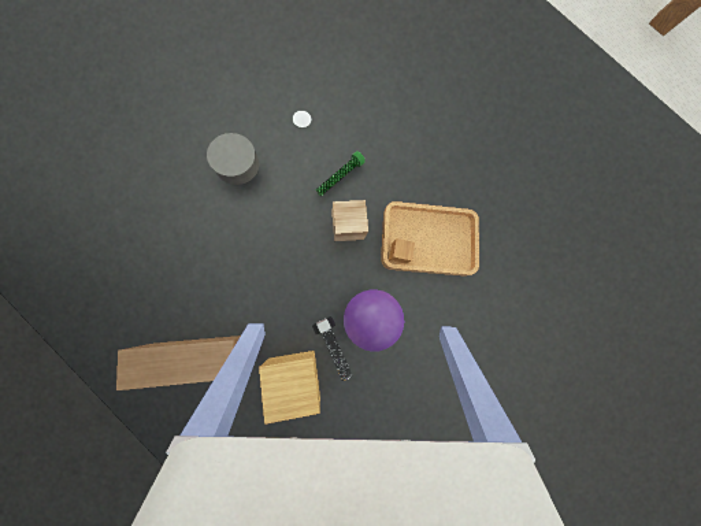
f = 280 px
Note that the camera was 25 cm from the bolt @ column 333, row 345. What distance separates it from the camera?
25 cm.

